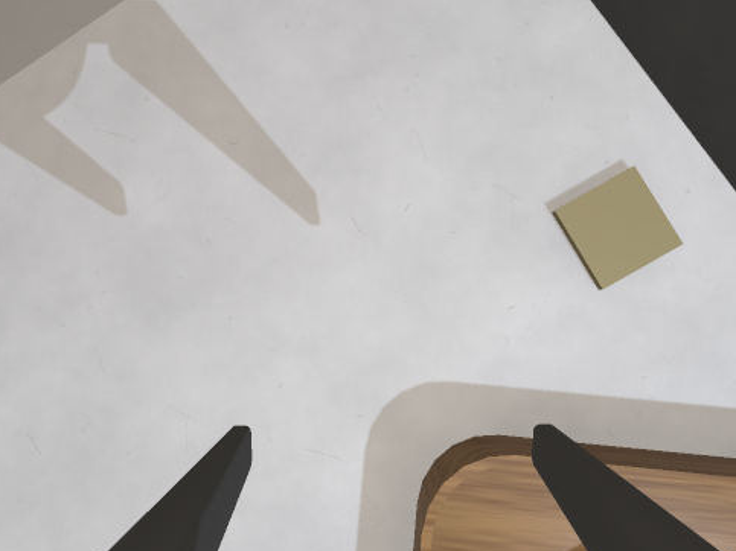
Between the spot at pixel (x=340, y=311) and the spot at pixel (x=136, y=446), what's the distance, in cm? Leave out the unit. 12.7
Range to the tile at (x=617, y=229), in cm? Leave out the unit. 22.3
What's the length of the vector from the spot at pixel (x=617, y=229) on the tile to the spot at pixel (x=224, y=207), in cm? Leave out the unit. 20.1
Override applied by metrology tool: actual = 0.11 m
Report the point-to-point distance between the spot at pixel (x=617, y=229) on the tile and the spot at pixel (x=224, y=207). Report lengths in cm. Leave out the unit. 11
